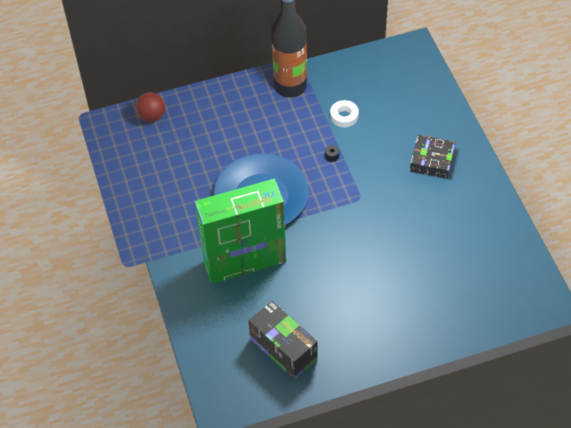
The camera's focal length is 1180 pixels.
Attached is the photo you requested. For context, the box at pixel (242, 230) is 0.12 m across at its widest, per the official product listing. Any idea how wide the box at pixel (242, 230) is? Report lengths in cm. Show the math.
Real size = 12.0 cm, as given
So the width is 12.0 cm.
